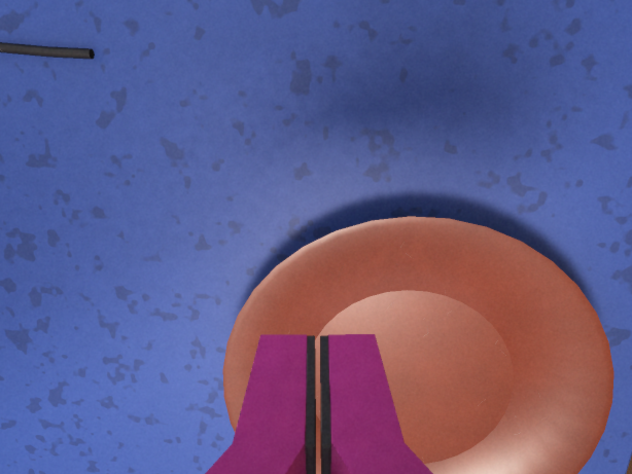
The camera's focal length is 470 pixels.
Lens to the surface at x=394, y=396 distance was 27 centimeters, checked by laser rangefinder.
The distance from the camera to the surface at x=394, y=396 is 27 centimeters.
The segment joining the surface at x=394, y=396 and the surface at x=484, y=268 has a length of 9.3 centimeters.
